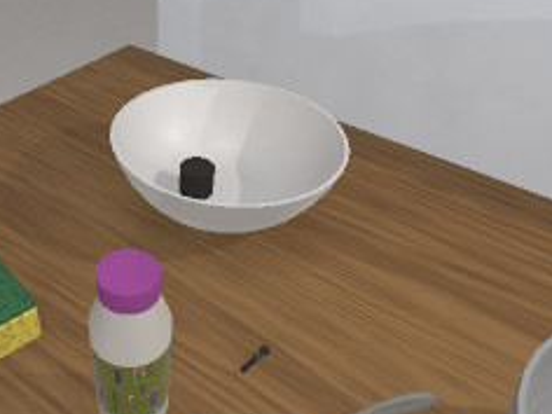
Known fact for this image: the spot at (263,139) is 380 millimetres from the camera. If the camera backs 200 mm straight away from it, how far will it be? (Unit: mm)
That would be 580 mm.
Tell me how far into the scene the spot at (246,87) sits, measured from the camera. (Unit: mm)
That's 378 mm.
